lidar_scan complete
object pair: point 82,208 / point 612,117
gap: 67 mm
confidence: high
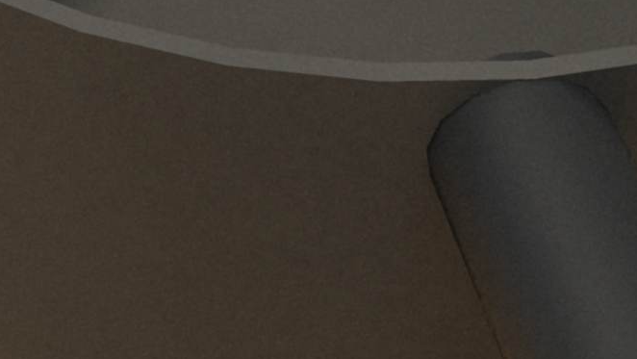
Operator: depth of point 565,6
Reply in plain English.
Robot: Relative to the camera, point 565,6 sits at a depth of 392 mm.
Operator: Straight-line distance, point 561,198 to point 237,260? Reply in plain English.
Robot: Going straight from point 561,198 to point 237,260 covers 55 mm.
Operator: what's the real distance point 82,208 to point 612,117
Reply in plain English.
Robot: Measured point to point, point 82,208 and point 612,117 are 67 mm apart.
